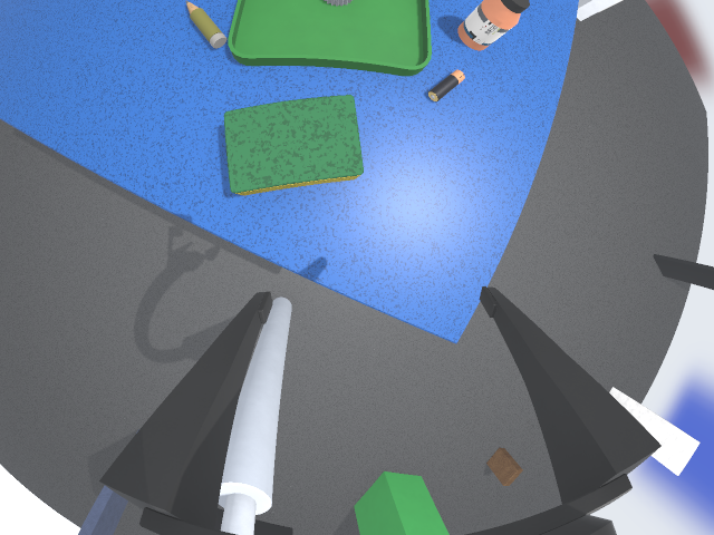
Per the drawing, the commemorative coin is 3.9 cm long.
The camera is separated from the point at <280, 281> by 119.8 cm.
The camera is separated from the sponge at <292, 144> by 22.4 cm.
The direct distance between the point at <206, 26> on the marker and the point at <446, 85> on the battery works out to 26.3 cm.
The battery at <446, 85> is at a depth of 25.9 cm.
